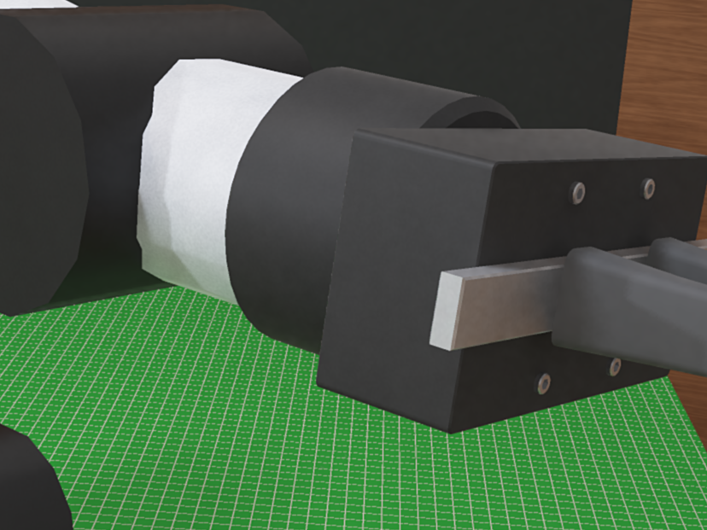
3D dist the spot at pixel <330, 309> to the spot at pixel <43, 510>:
285 millimetres
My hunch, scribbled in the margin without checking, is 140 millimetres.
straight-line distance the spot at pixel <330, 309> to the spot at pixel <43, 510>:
285 millimetres
